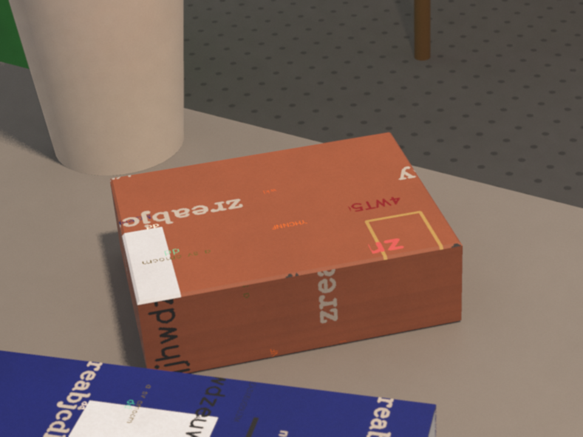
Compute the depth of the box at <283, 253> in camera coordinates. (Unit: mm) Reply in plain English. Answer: The box at <283, 253> has a depth from the camera of 365 millimetres.
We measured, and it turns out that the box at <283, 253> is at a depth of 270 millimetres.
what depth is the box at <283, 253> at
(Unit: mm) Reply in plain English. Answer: Relative to the camera, the box at <283, 253> sits at a depth of 270 millimetres.
